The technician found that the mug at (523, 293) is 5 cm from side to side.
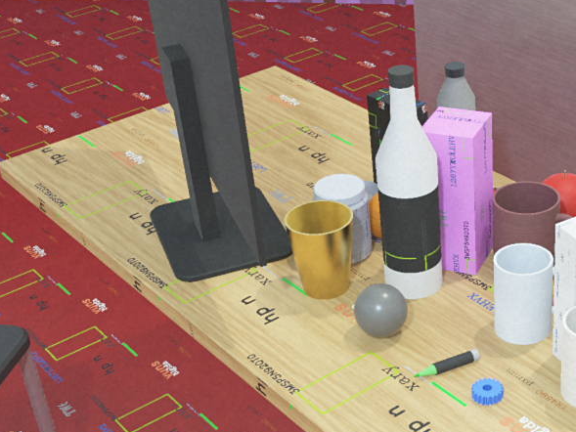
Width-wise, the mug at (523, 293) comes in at 5 cm.
